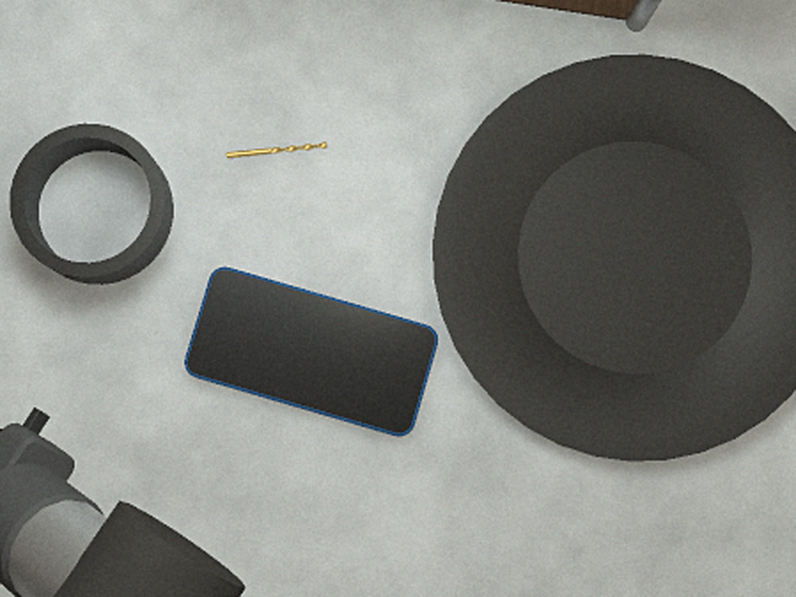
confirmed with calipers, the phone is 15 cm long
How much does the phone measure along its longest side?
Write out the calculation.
Physical size ~ 15.0 cm (from the question)
There's nothing to calculate: the length is 15.0 cm.
